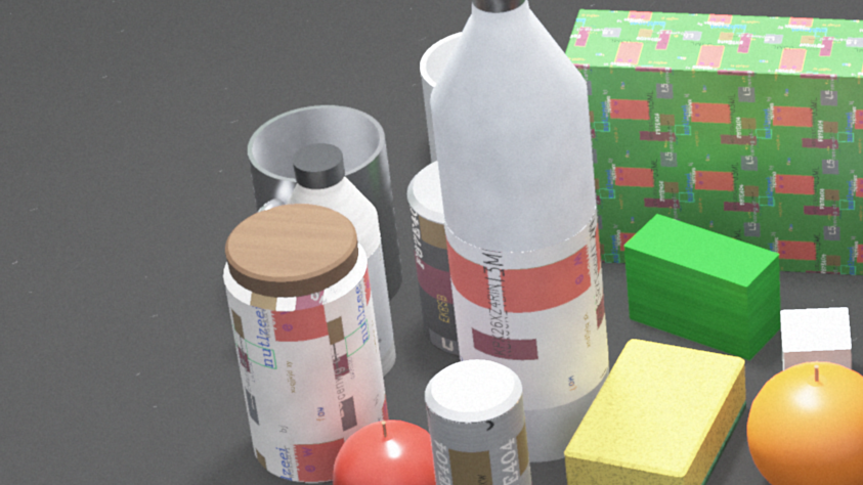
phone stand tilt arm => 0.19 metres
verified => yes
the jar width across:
0.08 metres.
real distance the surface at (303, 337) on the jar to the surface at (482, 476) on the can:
0.15 metres.
